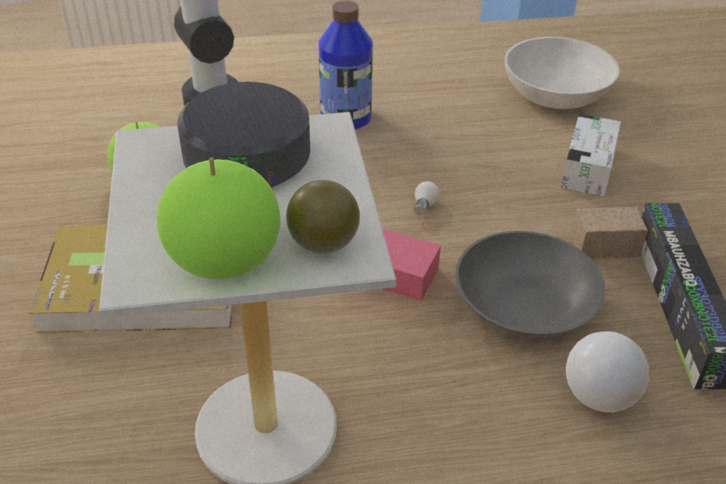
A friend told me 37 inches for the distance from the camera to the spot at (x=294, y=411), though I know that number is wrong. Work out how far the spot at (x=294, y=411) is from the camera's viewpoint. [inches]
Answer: Close to 27.8 inches.
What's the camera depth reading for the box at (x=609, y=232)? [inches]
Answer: I'd estimate 33.1 inches.
